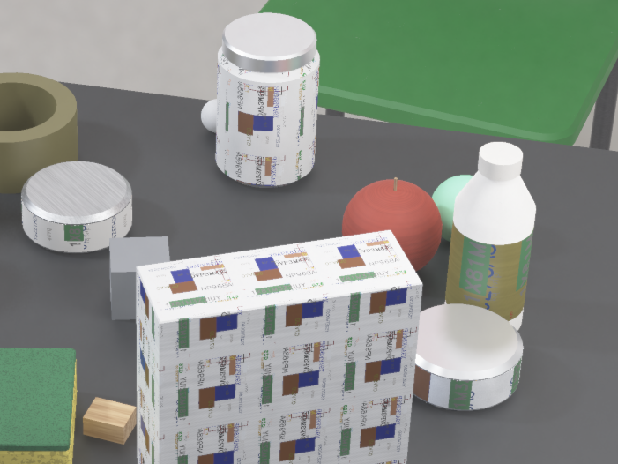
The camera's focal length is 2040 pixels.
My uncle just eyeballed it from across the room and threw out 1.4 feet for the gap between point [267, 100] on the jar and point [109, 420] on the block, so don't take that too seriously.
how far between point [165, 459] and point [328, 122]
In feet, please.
1.9
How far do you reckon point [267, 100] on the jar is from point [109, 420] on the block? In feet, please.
1.1
